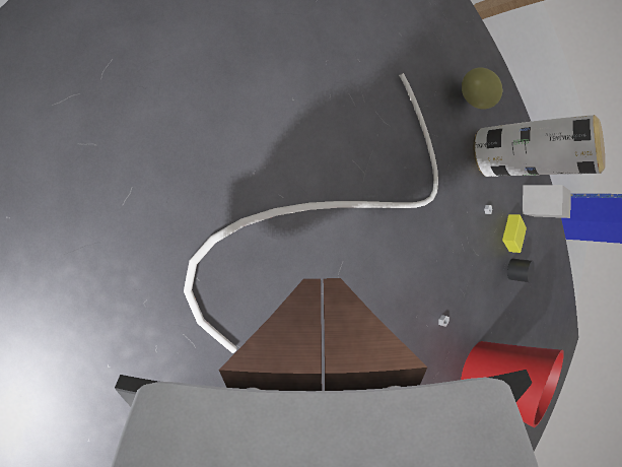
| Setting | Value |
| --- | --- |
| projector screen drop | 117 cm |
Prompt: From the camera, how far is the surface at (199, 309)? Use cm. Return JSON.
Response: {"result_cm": 15.5}

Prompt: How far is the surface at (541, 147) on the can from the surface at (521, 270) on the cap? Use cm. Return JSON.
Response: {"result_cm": 17.9}

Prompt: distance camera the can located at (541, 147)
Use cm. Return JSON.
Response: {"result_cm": 22.9}

